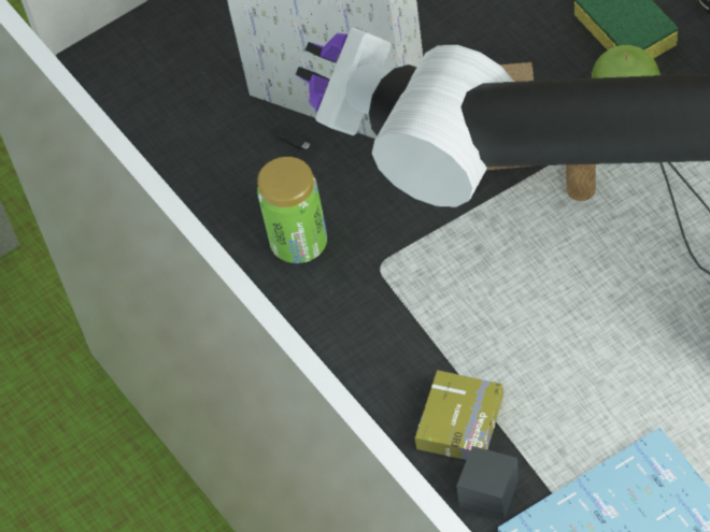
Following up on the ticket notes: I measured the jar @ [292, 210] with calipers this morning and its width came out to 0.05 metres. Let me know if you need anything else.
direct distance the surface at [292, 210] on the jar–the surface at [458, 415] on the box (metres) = 0.23
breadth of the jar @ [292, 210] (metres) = 0.05
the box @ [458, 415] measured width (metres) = 0.06
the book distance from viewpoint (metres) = 1.7
